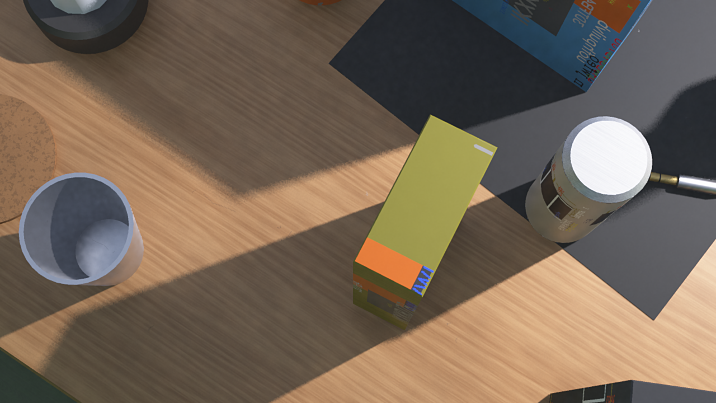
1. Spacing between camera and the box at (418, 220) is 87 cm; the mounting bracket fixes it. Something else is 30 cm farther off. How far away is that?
It works out to 117 cm.
